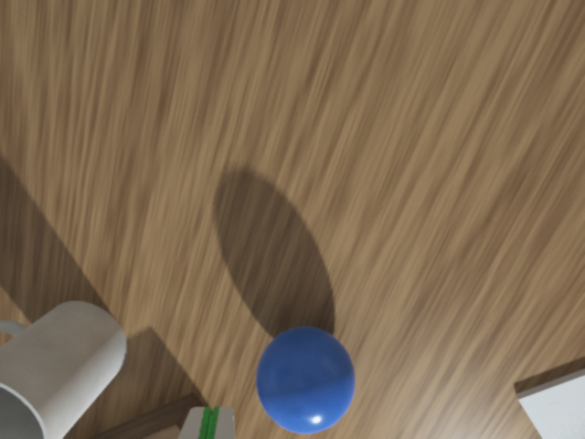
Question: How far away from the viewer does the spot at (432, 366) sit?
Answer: ~29.2 cm

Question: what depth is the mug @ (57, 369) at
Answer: ~26.5 cm

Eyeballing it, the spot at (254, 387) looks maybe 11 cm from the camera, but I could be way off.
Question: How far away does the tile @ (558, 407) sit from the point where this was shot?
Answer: ~28 cm

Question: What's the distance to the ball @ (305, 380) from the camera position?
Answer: ~24.1 cm

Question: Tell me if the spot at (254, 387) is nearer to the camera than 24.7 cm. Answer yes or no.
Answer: no

